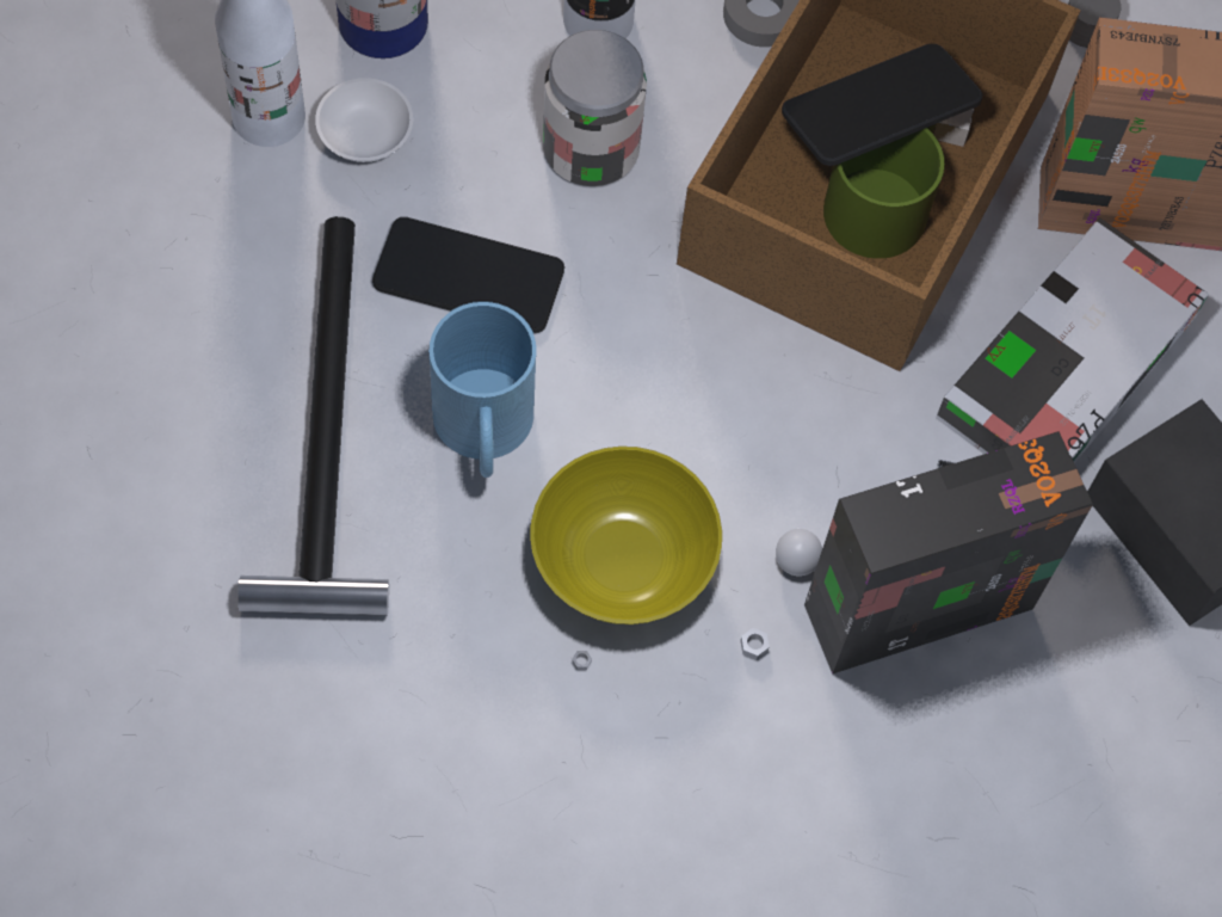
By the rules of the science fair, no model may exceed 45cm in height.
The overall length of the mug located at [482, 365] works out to 13cm.
